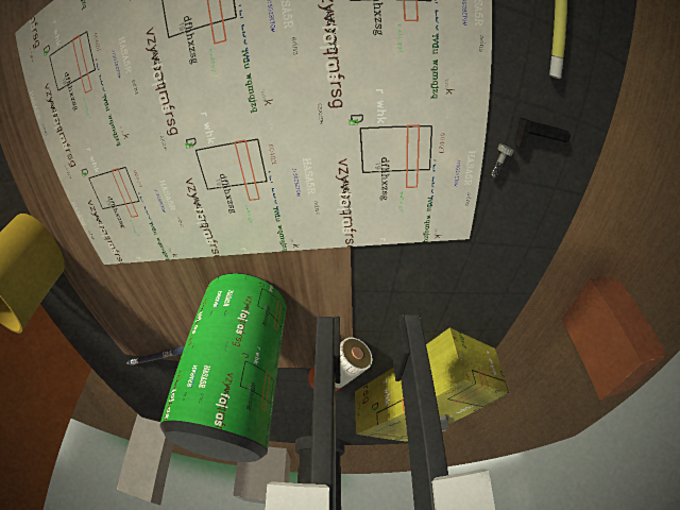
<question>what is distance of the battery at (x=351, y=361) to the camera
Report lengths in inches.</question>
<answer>9.8 inches, roughly.</answer>
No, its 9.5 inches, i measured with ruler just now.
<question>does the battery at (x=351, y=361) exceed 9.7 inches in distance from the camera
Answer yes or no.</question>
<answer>No</answer>
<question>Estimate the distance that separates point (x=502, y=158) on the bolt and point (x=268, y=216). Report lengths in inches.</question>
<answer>5.6 inches</answer>
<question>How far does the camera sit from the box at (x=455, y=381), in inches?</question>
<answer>The depth is 8.8 inches.</answer>
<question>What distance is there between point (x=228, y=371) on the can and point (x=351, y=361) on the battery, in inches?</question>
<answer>It comes to 4.5 inches.</answer>
